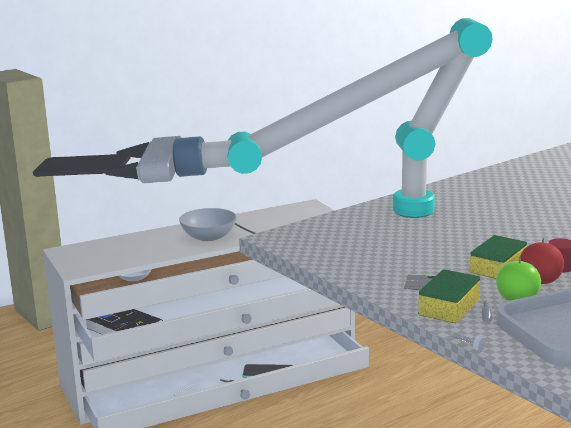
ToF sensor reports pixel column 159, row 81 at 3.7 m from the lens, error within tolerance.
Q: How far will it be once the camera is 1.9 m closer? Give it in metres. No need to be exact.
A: 1.8 m.
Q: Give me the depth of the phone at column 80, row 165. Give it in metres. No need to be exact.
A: Approximately 1.8 m.
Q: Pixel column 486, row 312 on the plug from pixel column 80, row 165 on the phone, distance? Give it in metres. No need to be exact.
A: Approximately 0.8 m.
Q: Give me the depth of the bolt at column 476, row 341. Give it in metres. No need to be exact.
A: Approximately 1.4 m.
